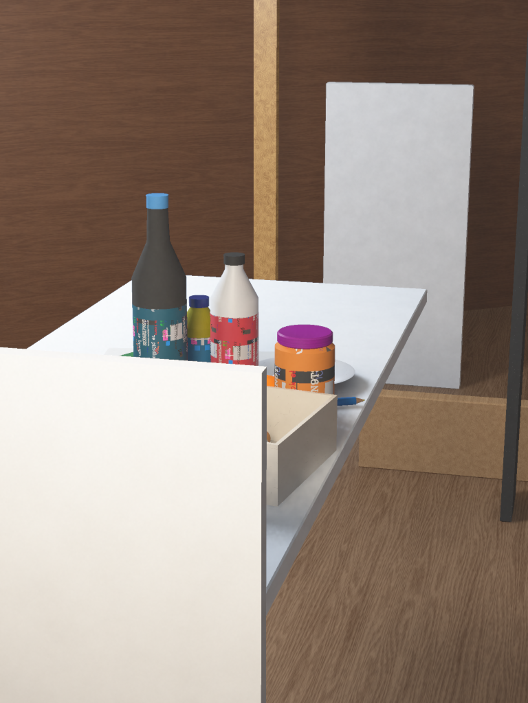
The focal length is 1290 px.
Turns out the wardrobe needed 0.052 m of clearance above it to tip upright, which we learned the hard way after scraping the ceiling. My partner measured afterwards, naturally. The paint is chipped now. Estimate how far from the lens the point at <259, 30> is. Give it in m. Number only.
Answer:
4.24
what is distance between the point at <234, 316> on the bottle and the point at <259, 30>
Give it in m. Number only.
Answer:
2.62
